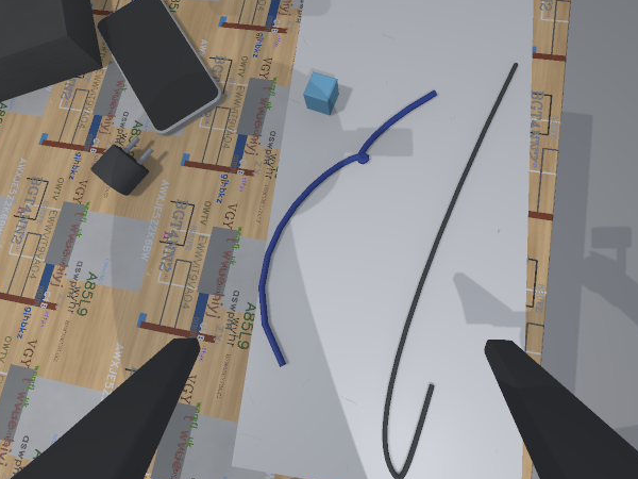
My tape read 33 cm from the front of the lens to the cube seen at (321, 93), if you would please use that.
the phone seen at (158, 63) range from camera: 38.3 cm
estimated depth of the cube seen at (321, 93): 33 cm
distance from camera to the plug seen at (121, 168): 34.1 cm
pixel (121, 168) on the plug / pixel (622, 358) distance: 142.7 cm
